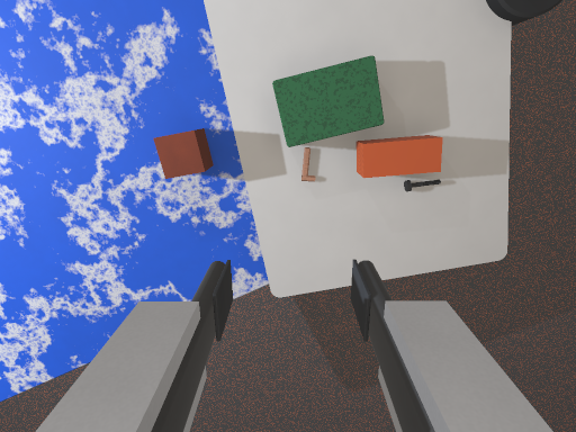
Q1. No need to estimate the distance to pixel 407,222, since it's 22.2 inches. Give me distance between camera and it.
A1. 22.2 inches.

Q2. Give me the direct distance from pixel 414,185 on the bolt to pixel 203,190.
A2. Roughly 13.7 inches.

